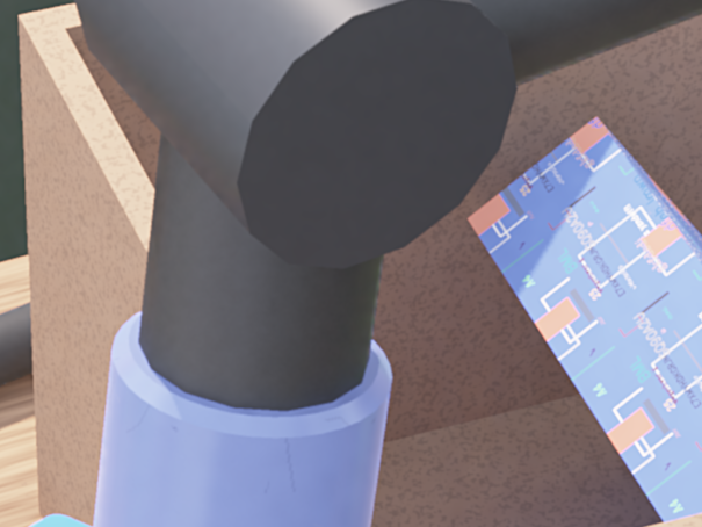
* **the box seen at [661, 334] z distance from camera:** 126cm
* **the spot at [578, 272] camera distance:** 129cm
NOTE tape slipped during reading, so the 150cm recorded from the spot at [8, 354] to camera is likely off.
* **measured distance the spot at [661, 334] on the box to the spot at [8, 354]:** 29cm
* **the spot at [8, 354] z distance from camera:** 145cm
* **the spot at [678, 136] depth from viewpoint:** 140cm
